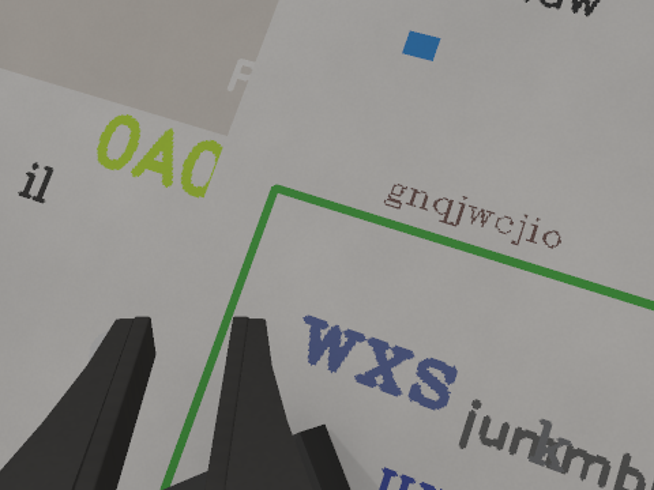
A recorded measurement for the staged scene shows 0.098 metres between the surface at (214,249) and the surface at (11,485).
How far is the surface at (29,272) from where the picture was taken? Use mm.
162 millimetres
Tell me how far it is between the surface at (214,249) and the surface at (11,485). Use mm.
98 millimetres
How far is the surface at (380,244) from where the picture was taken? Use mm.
150 millimetres
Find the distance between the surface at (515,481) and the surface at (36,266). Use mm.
110 millimetres
